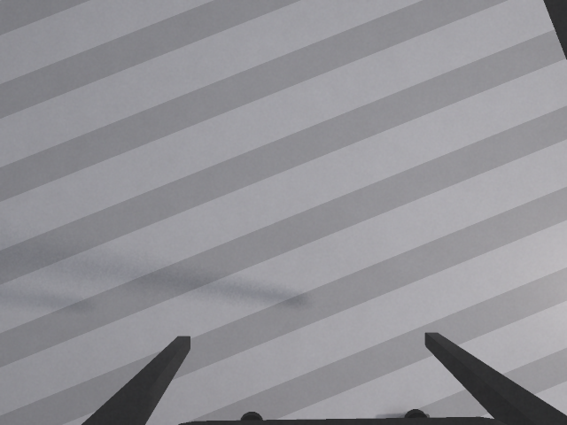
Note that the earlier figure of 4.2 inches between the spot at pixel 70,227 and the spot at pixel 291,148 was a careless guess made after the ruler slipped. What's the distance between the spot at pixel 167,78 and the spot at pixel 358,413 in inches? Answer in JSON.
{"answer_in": 7.8}
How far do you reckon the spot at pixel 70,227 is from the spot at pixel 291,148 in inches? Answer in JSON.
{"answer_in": 4.7}
